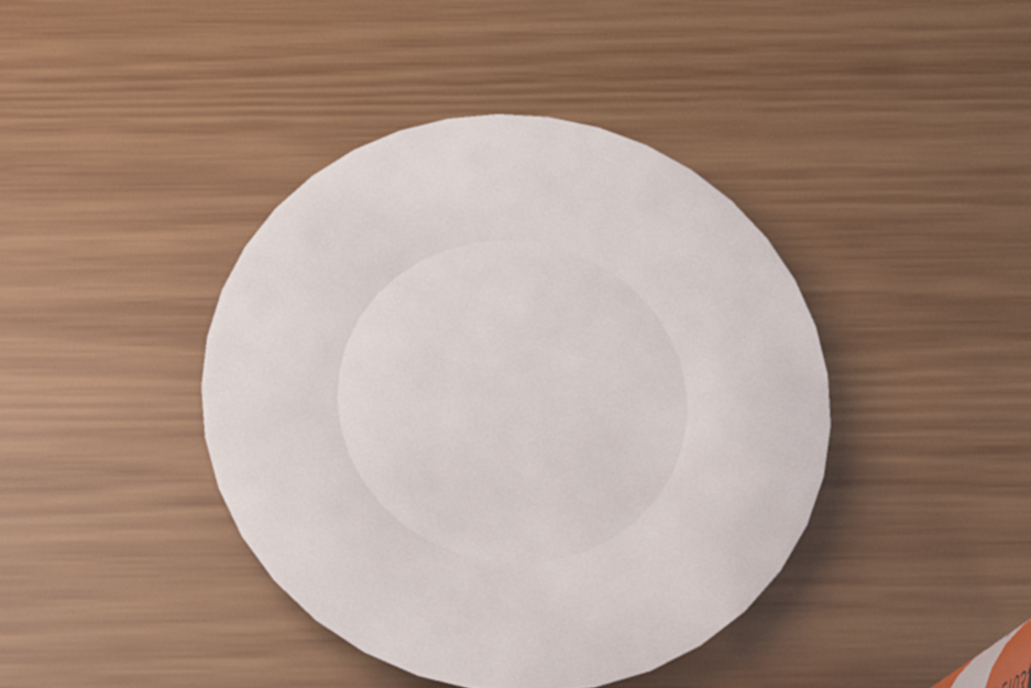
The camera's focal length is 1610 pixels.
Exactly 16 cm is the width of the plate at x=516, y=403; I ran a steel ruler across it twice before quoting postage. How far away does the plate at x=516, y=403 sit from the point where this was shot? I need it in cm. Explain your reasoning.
True size ≈ 16.0 cm (given)
Edges: (218, 304), (813, 503)
Size in pixels = √((813 − 218)² + (503 − 304)²) = 627 px
Depth = focal length × true size ÷ size in pixels = 1610 × 16.0 ÷ 627 = 41.1 cm
